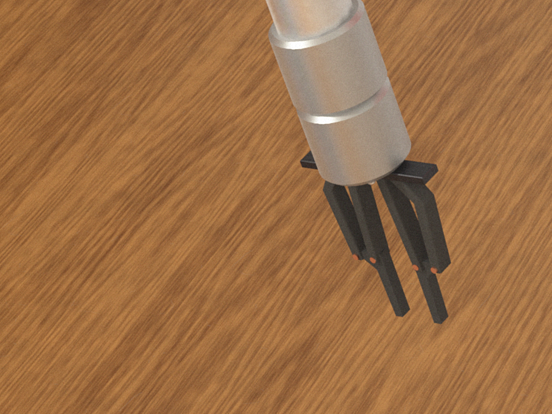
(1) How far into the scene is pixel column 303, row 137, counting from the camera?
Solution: 368 cm
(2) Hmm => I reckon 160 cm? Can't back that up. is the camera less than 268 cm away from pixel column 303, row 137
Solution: No
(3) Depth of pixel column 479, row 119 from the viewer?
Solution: 369 cm
